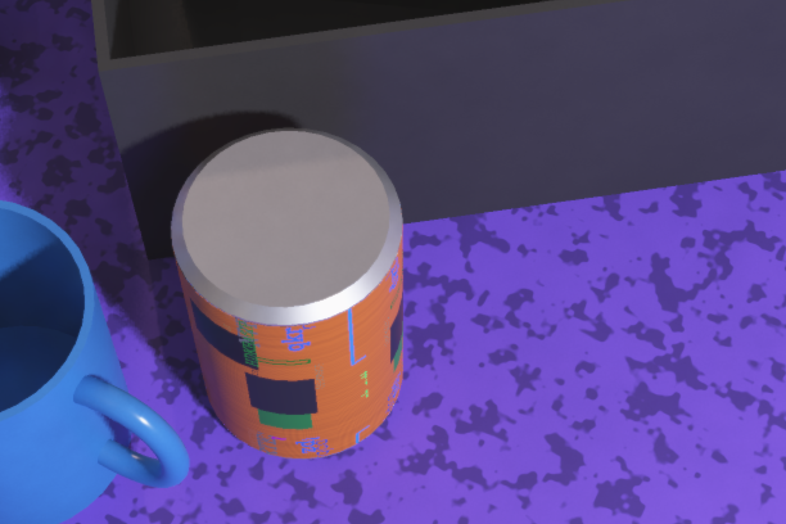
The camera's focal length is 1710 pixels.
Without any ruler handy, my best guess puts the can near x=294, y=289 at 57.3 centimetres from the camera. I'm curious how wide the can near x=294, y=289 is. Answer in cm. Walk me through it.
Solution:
Depth ≈ 55.1 cm
Opposite edges: (184, 294), (402, 294)
Apparent span = 402 - 184 = 218 px
Actual span = depth · apparent span / focal length = 55.1 · 218 / 1710 = 7.0 cm
